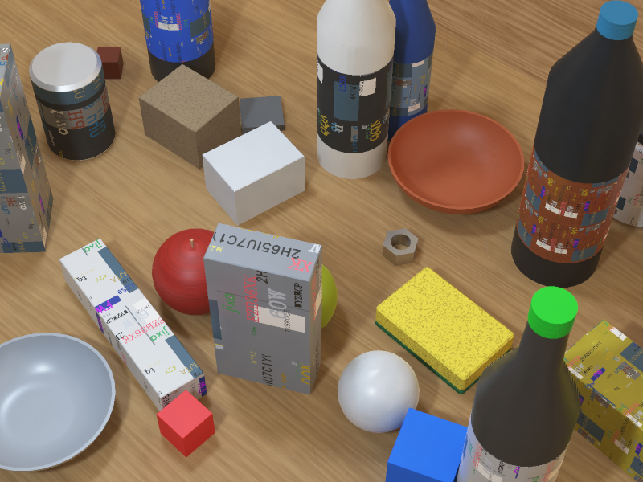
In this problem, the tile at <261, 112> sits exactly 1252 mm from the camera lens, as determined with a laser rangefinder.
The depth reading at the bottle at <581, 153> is 965 mm.
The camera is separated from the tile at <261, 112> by 1252 mm.
